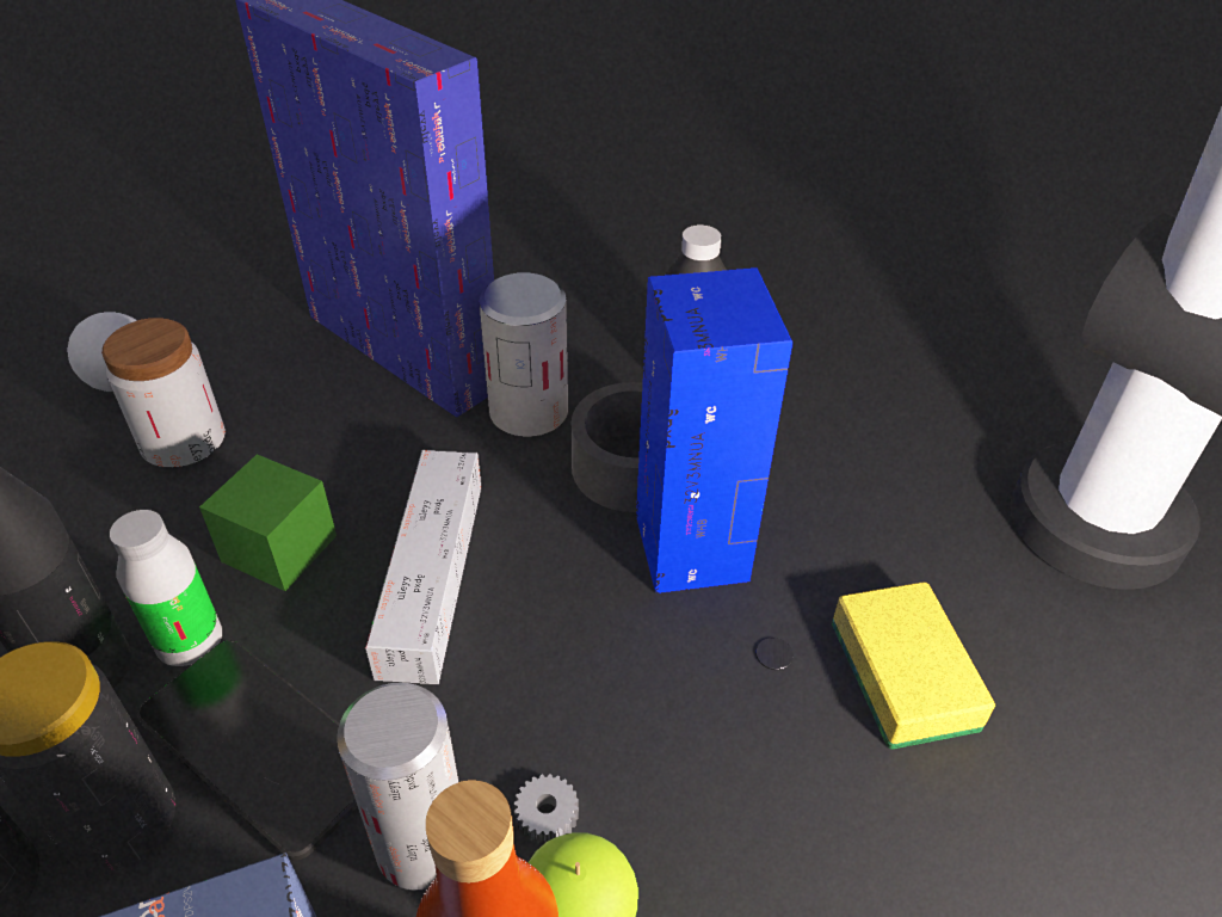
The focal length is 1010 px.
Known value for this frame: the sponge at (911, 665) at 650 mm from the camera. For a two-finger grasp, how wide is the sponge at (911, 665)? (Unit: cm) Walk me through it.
Depth = 65.0 cm (from the question)
Edge pixels: (861, 686), (959, 641)
Span in pixels = √((959 - 861)² + (686 - 641)²) = 108 px
Actual span = depth × span in pixels / focal length = 65.0 × 108 / 1010 = 7.0 cm
